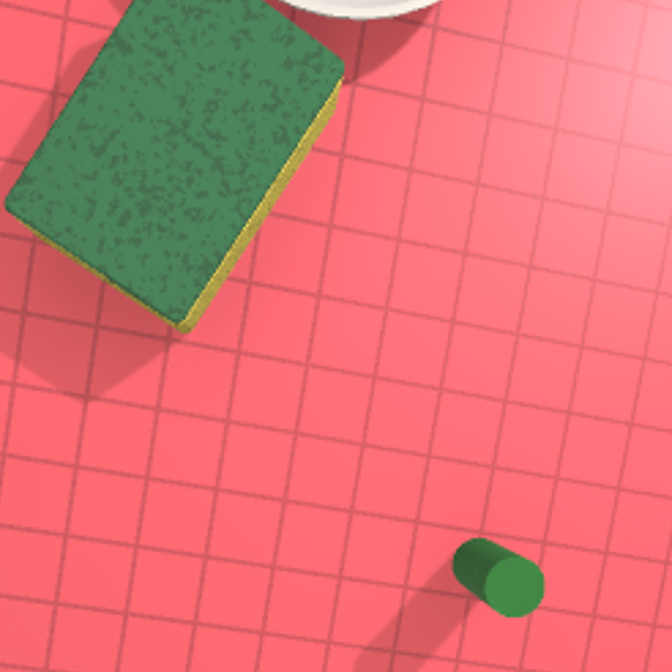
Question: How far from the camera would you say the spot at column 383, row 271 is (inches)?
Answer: about 13 inches

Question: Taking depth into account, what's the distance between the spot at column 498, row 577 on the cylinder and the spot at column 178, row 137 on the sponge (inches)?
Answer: about 7 inches

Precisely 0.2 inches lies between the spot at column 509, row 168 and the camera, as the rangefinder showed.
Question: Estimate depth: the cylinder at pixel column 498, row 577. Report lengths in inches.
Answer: about 11 inches

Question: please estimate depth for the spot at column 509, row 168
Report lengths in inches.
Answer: 0.2 inches can't be right. It looks like about 13 inches.

